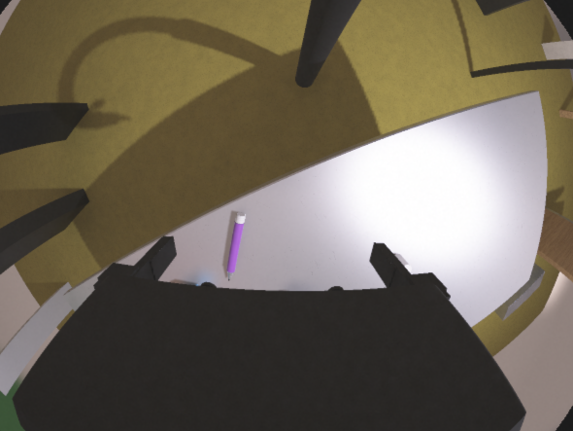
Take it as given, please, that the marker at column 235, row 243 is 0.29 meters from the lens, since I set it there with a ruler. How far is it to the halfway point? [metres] 0.145 meters.
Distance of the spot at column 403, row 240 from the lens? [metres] 0.307 meters.
